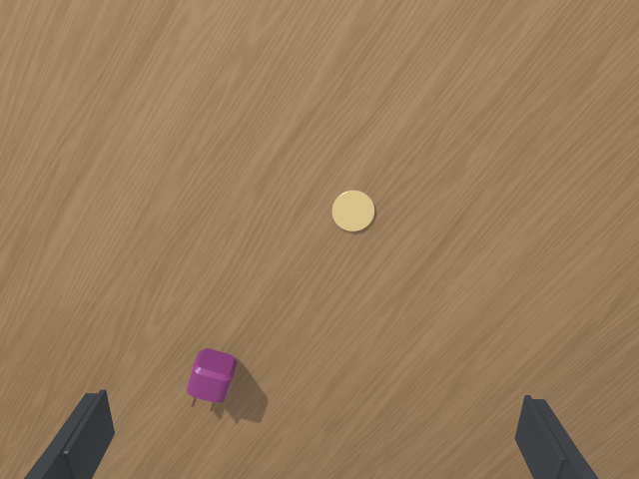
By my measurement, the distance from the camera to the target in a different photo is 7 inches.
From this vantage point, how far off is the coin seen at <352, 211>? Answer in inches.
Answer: 11.4
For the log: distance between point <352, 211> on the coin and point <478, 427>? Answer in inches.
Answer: 7.6
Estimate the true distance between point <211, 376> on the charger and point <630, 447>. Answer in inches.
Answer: 12.3
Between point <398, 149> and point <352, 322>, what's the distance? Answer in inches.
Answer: 4.7
